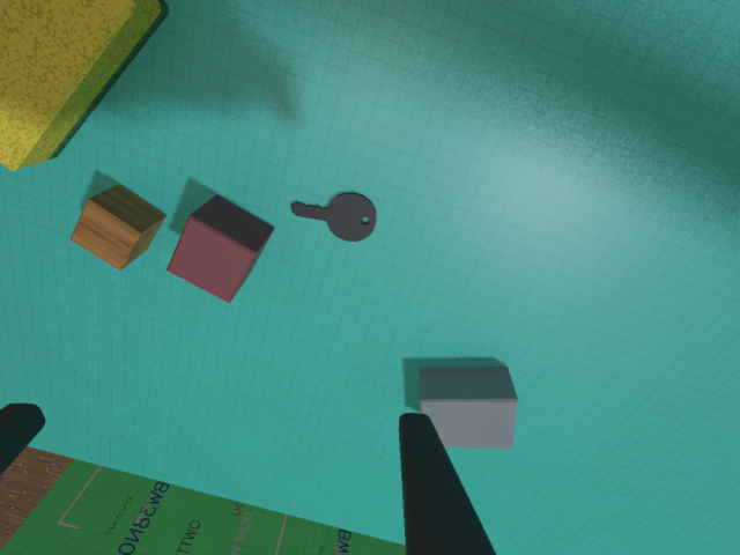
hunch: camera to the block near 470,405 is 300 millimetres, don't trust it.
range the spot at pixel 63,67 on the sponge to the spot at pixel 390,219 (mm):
150
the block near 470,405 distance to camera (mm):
232
